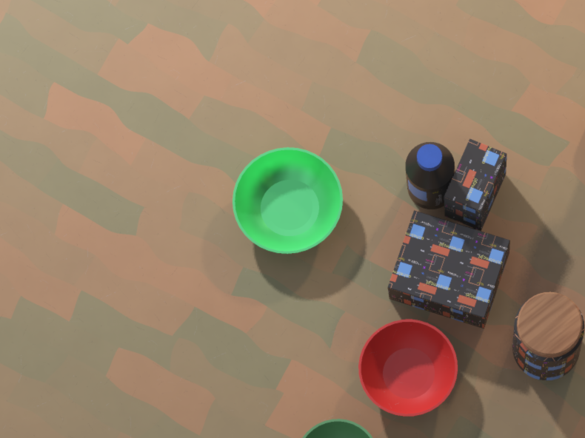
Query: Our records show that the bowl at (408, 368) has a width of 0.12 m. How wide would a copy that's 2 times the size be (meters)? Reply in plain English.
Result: That would be 0.24 m.
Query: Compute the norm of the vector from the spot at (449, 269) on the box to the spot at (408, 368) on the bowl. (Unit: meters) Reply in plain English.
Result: Going straight from the spot at (449, 269) on the box to the spot at (408, 368) on the bowl covers 0.13 m.
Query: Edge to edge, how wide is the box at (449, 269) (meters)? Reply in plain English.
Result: Width-wise, the box at (449, 269) comes in at 0.13 m.
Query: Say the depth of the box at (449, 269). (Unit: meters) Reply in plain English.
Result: The box at (449, 269) has a depth from the camera of 2.74 m.
